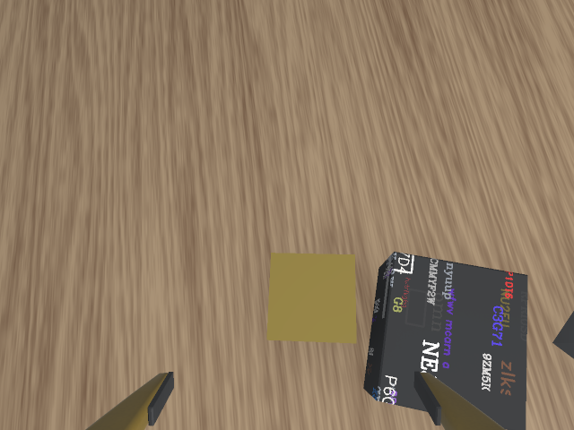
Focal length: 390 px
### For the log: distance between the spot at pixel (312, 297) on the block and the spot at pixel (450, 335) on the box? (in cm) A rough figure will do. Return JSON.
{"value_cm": 7}

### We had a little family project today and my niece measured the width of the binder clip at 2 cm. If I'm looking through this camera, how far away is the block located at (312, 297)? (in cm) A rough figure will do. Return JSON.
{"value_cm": 20}

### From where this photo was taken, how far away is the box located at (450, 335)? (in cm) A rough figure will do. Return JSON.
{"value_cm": 19}

